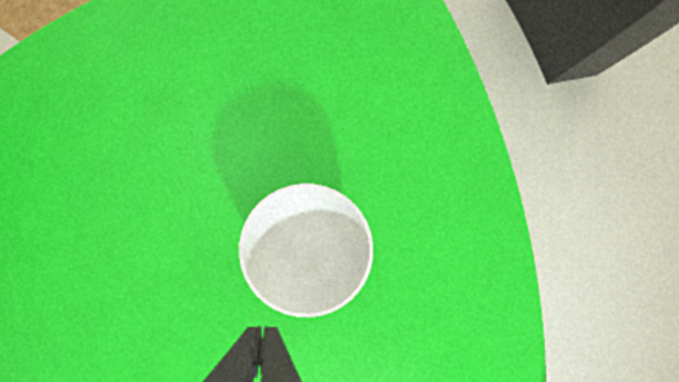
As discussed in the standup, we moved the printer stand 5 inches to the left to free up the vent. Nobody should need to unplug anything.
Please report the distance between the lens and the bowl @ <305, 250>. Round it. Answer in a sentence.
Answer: The bowl @ <305, 250> has a depth from the camera of 14 inches.
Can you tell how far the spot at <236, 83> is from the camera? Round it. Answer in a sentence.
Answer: The spot at <236, 83> has a depth from the camera of 15 inches.
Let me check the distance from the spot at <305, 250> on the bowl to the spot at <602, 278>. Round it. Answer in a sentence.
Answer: A string stretched from the spot at <305, 250> on the bowl to the spot at <602, 278> would measure 70 inches.
